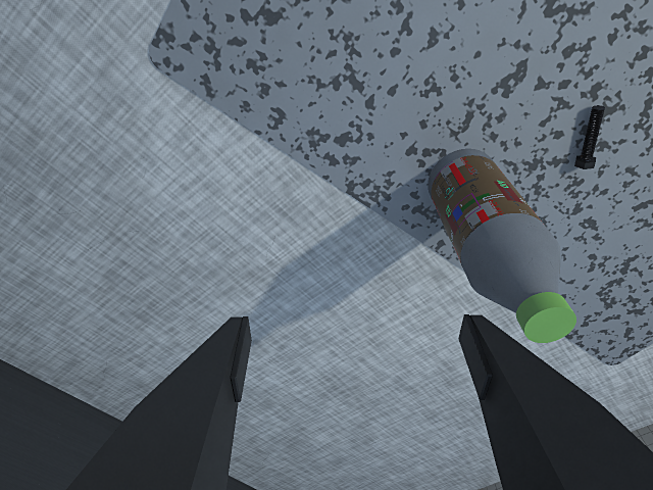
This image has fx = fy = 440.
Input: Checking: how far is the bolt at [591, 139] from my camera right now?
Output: 37.9 cm
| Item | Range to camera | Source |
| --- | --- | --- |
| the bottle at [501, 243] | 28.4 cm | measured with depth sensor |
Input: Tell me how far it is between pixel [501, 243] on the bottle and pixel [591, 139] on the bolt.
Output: 17.2 cm
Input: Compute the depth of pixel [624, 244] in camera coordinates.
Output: 45.6 cm
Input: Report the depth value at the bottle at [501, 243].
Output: 28.4 cm
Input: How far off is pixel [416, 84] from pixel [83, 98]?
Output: 27.2 cm
